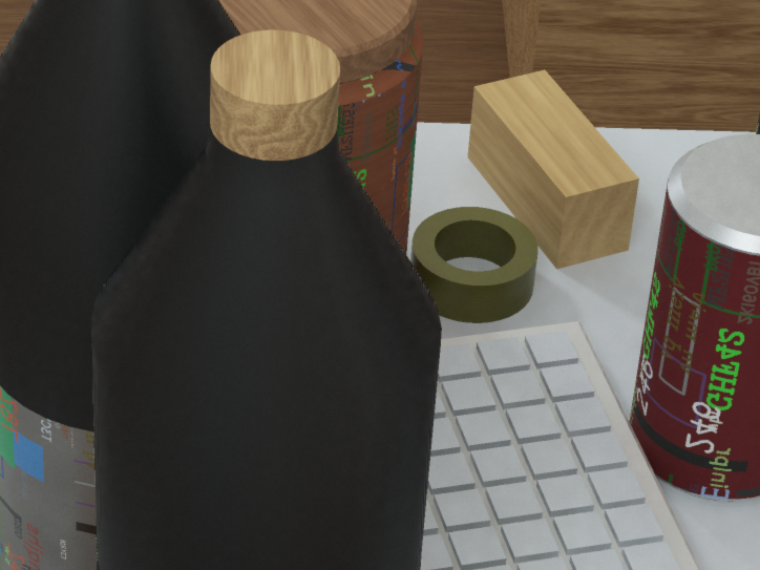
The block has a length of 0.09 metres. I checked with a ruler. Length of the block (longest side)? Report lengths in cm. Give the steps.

Actual size ≈ 9.0 cm (as stated)
So the length is 9.0 cm.
